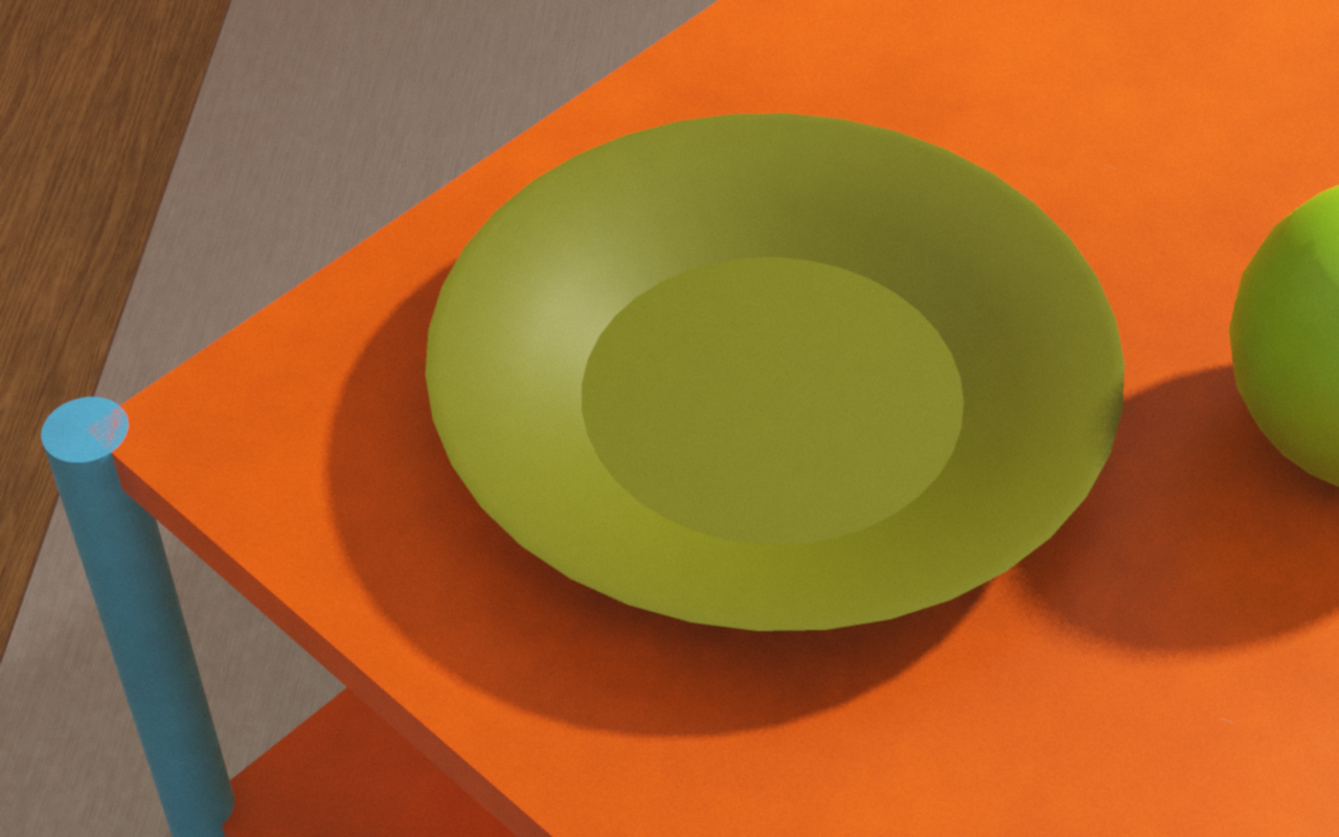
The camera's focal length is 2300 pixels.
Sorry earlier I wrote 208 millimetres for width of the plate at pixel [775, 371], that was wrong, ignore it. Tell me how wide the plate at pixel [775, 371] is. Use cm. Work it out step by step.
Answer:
Depth: about 51.3 cm
Edges: (426, 371), (1124, 371)
Span in pixels = 1124 - 426 = 698 px
Actual span = depth * span in pixels / focal length = 51.3 * 698 / 2300 = 15.6 cm
